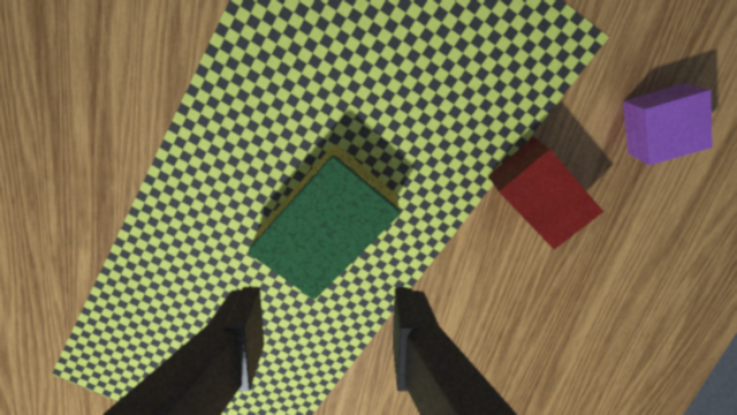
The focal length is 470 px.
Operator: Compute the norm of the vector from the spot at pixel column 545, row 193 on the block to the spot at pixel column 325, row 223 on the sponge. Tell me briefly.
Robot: Roughly 6.4 inches.
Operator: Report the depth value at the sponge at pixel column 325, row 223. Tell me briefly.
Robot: Close to 13.8 inches.
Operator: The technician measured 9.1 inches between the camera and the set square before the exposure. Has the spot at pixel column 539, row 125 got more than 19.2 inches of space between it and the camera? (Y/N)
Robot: N
